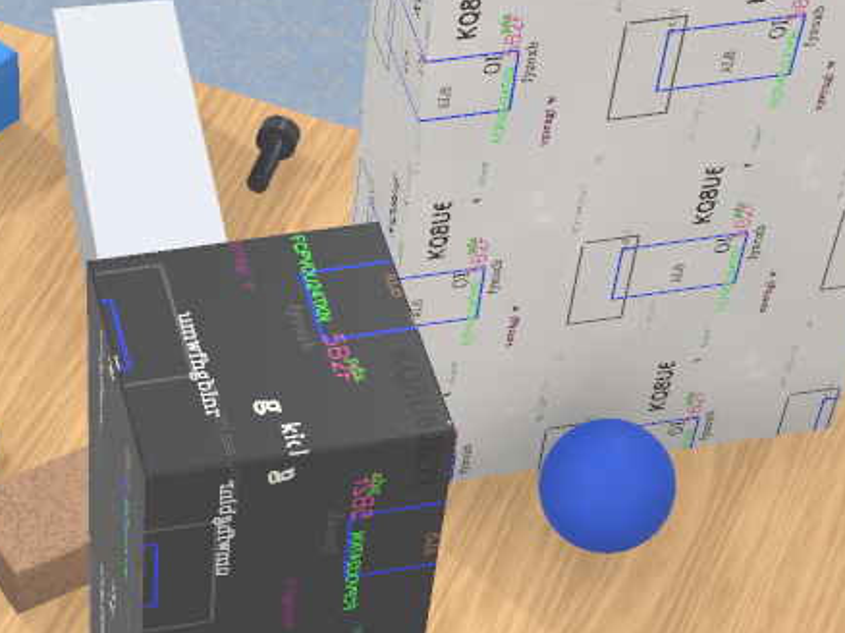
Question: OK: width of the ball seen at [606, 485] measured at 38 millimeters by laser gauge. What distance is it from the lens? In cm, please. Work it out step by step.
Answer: Physical span: about 3.8 cm (given)
Edges: (539, 486), (676, 486)
Apparent span = 676 - 539 = 137 px
Focal length: about 2590 px
Distance from the camera = focal length * physical span / apparent span = 2590 * 3.8 / 137 = 71.8 cm
